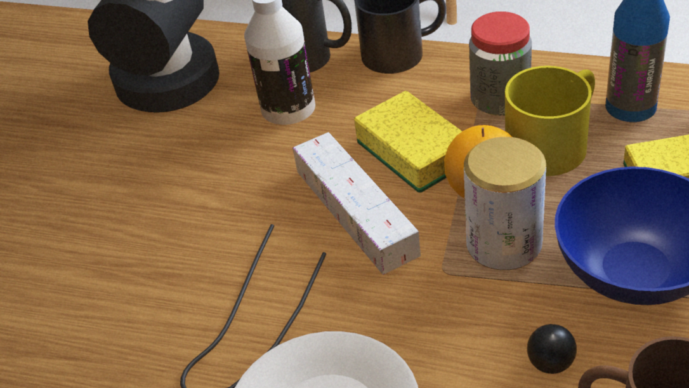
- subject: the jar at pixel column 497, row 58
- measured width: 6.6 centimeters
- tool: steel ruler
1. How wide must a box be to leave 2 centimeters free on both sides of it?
10.6 centimeters
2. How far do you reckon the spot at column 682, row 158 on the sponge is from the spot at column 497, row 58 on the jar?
21.9 centimeters
